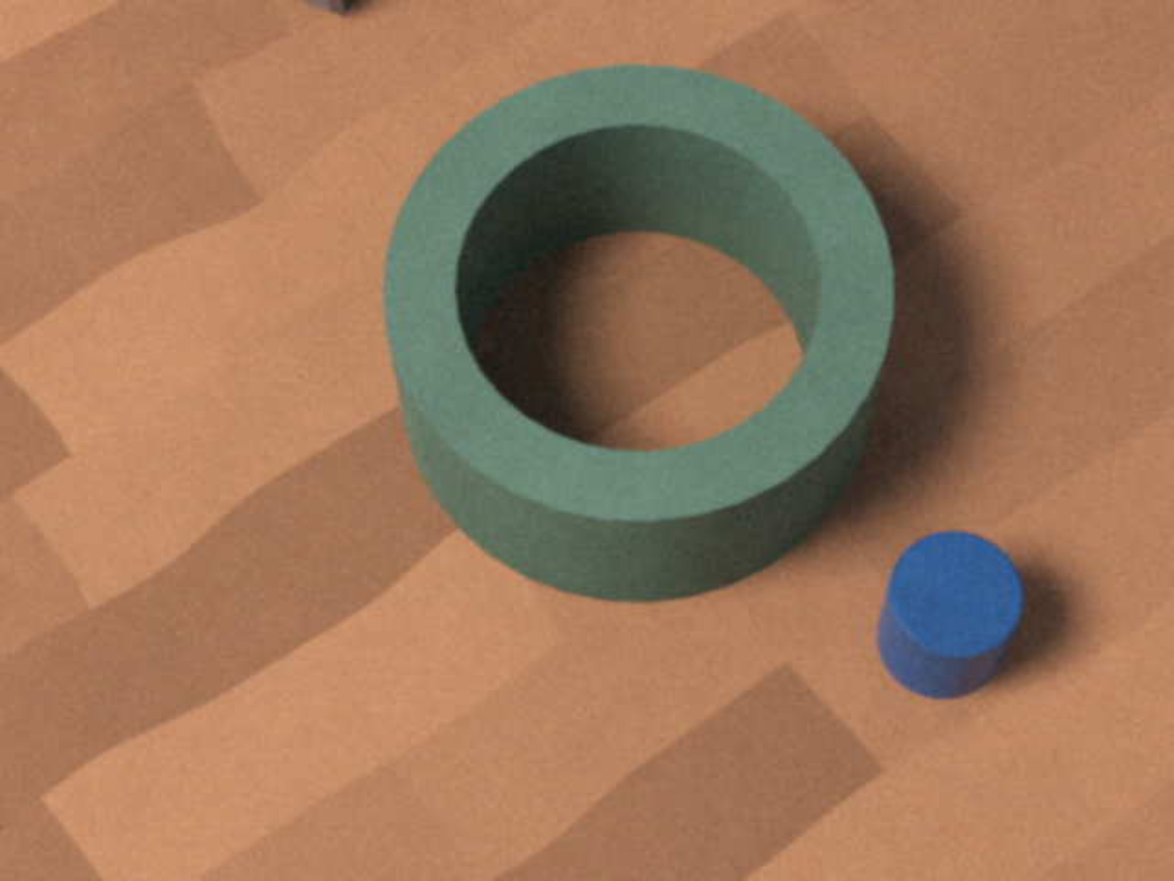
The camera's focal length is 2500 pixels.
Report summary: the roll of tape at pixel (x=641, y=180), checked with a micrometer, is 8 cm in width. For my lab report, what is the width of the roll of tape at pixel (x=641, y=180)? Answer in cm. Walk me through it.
Actual size = 8.0 cm (from the question)
So the width is 8.0 cm.
